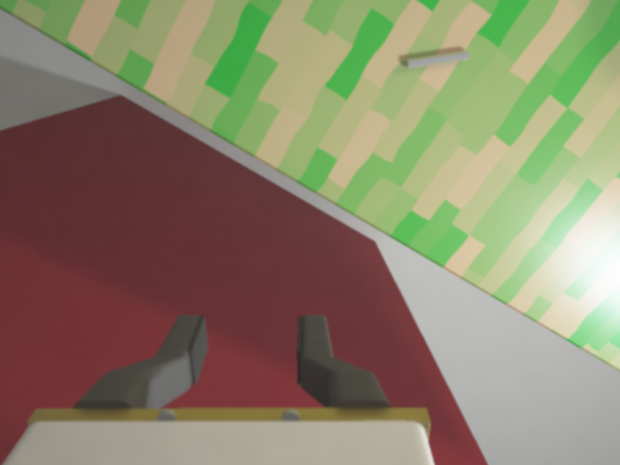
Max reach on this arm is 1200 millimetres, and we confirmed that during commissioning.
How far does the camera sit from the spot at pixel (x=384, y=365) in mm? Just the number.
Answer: 577
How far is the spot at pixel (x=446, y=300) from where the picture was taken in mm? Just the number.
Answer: 1177
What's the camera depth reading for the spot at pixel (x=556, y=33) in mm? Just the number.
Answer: 271
